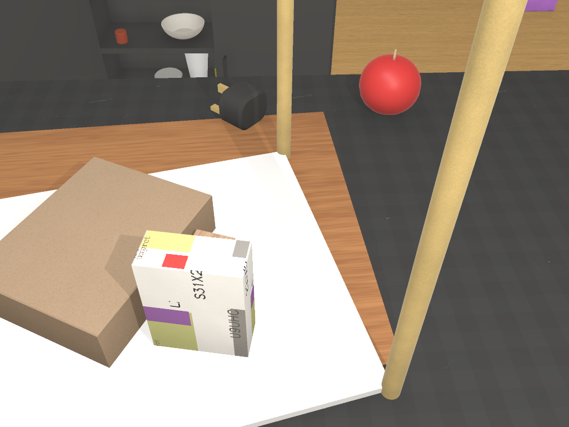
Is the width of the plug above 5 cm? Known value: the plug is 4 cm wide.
No
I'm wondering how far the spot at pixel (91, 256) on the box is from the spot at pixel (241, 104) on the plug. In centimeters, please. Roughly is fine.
18 cm
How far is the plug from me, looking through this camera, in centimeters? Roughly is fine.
44 cm
